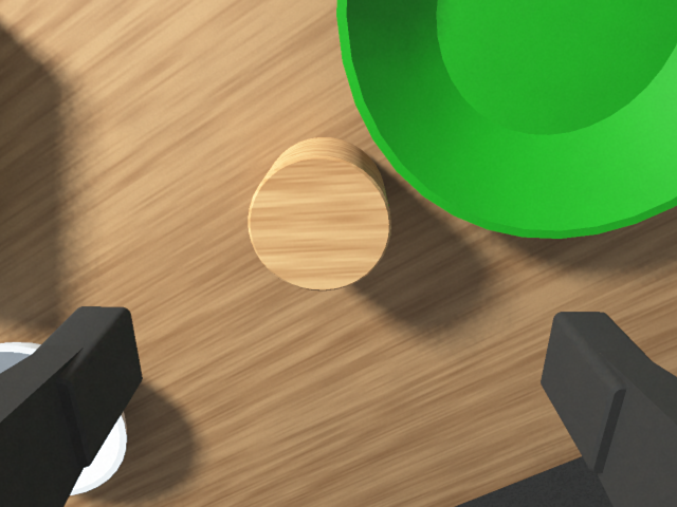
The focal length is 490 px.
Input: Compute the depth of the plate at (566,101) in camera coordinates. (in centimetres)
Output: 17.5
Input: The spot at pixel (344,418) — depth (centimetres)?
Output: 23.7
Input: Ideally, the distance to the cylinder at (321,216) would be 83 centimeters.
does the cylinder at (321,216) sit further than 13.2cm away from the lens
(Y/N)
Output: Y.
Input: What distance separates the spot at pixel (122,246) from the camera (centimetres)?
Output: 20.6
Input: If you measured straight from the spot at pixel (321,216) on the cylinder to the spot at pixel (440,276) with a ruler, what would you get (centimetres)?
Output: 7.1
